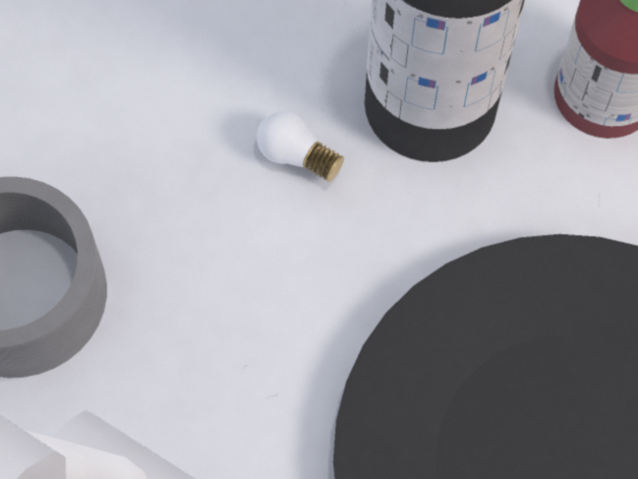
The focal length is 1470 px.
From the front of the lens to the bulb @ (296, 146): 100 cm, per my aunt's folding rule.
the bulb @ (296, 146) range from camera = 100 cm
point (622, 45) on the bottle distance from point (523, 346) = 21 cm
